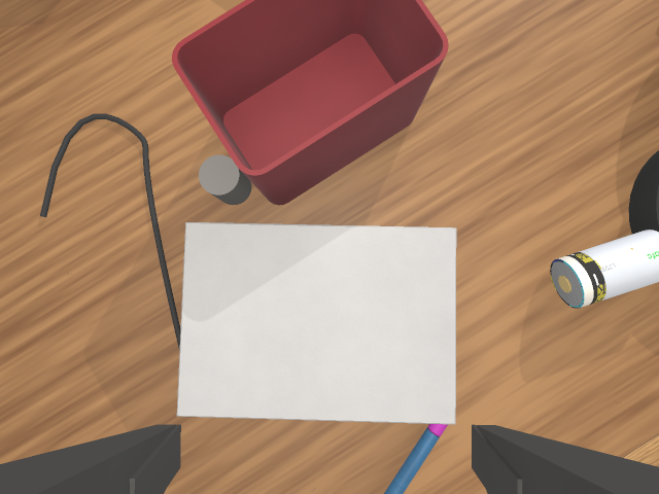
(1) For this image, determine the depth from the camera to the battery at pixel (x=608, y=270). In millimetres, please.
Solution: It's 244 mm away.
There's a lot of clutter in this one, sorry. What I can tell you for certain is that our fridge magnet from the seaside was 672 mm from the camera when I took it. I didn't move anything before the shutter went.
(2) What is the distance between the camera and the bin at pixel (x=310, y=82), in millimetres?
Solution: Its depth is about 285 mm.
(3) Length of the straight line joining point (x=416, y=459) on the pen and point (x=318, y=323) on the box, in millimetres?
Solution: That's roughly 116 mm.
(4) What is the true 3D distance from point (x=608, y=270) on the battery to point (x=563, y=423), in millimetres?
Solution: The distance is about 107 mm.
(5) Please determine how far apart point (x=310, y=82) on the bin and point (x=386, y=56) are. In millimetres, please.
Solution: Looks like 54 mm.
